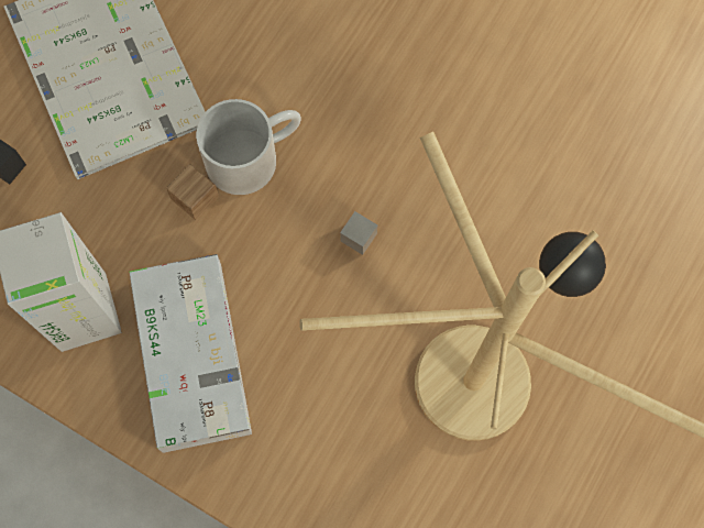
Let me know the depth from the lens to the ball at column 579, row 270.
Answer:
The range from the camera to the ball at column 579, row 270 is 91.6 centimeters.
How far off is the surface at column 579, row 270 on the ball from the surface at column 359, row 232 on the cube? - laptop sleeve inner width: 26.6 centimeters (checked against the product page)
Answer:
The direct distance between the surface at column 359, row 232 on the cube and the surface at column 579, row 270 on the ball works out to 31.1 centimeters.
